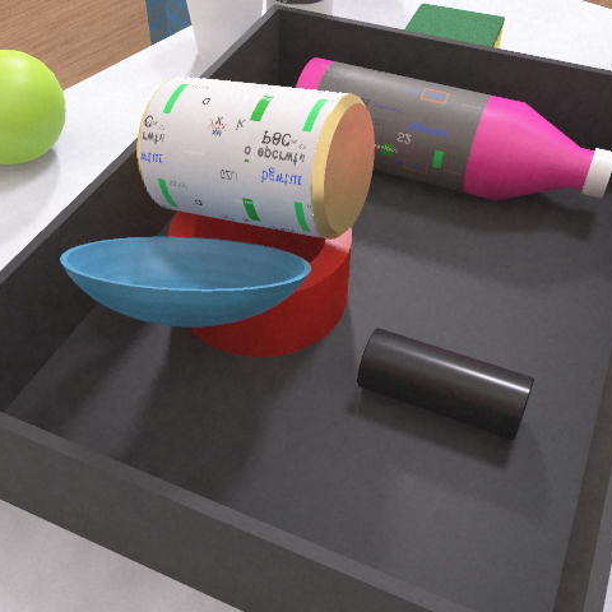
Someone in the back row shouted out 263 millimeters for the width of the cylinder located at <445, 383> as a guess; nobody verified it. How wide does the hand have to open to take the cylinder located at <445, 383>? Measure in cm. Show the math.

Depth: about 40.3 cm
Edge pixels: (433, 412), (453, 353)
Size in the image = sqrt((453 - 433)^2 + (412 - 353)^2) = 62 px
Focal length: about 790 px
Real size = depth * size in the image / focal length = 40.3 * 62 / 790 = 3.2 cm
